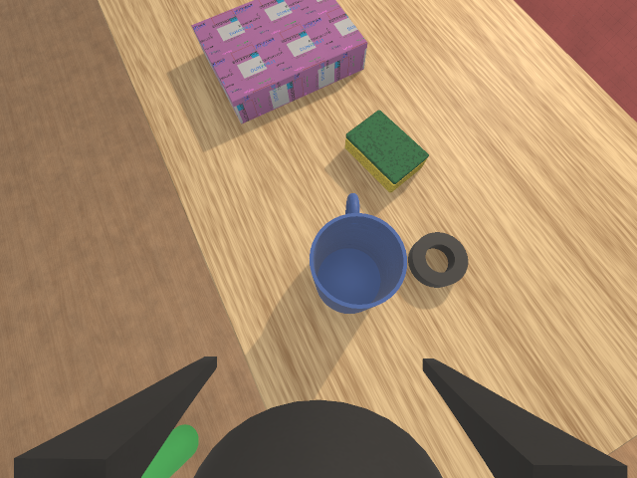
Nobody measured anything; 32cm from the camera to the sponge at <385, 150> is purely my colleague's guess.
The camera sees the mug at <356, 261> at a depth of 34cm.
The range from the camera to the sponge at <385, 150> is 35cm.
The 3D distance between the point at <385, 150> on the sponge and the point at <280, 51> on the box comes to 19cm.
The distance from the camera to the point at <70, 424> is 86cm.
